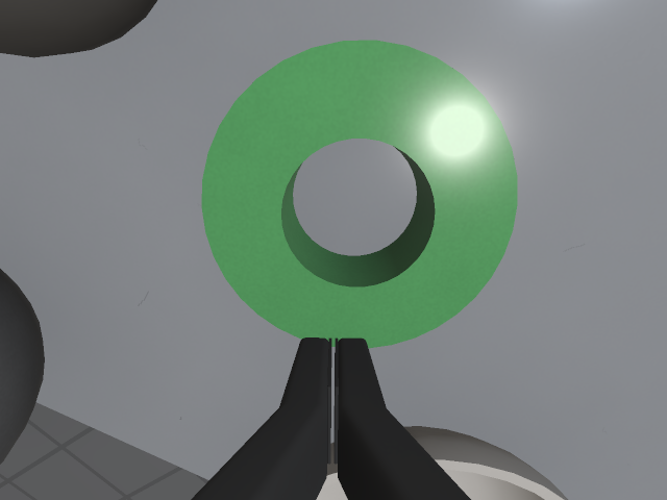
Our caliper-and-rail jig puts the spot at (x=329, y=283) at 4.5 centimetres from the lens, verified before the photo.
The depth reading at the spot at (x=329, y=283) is 4.5 centimetres.
